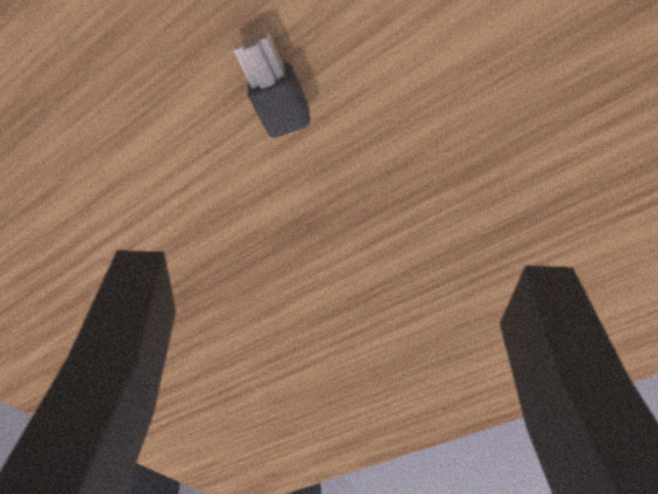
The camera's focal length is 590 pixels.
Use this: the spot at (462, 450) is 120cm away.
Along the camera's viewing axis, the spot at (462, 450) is 120cm out.
